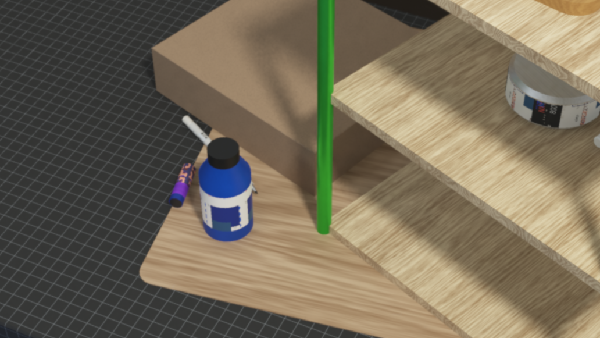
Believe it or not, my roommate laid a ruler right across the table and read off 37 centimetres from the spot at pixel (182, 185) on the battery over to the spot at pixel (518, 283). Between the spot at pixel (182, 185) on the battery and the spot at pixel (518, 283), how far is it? 37 centimetres
